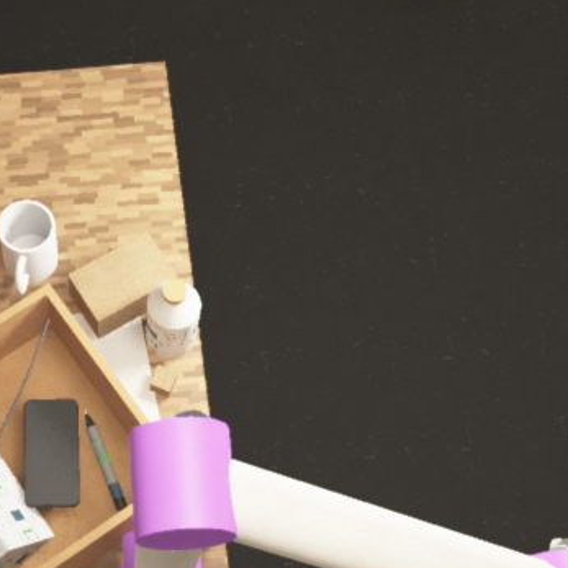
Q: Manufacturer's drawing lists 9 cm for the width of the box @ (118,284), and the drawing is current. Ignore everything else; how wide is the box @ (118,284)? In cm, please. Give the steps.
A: Physical size ≈ 9.0 cm (as stated)
So the width is 9.0 cm.
